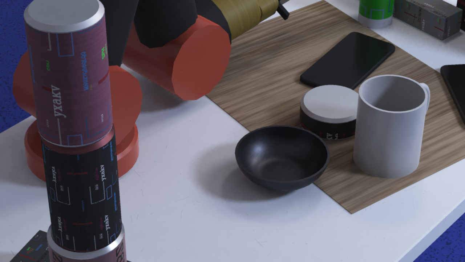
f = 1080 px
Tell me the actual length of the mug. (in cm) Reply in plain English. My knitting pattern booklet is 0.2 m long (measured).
Around 12.8 cm long.
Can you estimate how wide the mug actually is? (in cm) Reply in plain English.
Looks like 8.1 cm.
